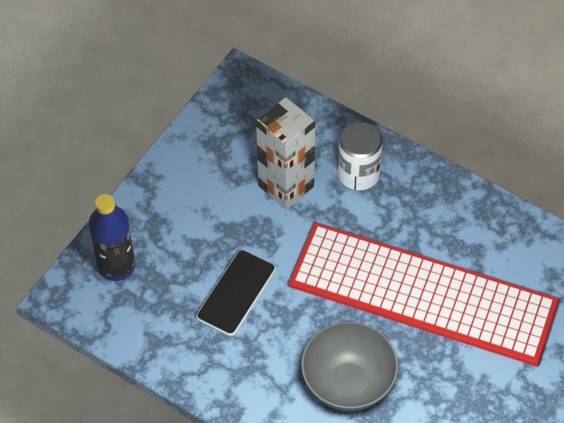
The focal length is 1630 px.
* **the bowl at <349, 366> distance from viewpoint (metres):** 2.67
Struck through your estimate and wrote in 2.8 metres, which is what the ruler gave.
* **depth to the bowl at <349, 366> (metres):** 2.8
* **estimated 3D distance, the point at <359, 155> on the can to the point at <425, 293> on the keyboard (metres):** 0.27
